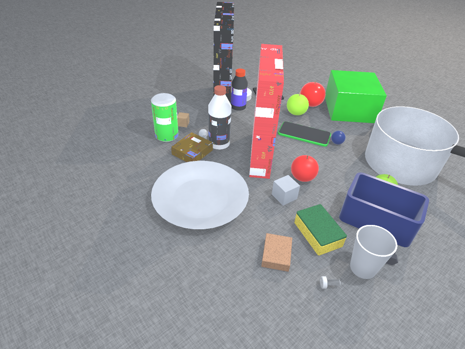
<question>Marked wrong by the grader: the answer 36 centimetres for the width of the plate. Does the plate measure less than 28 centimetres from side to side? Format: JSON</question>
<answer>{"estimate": true}</answer>
